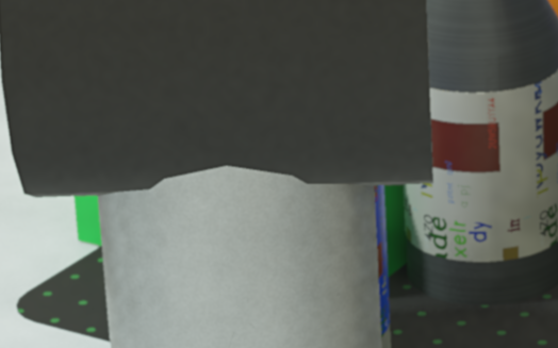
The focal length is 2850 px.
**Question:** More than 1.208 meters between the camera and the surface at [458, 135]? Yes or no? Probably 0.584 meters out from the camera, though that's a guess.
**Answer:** no

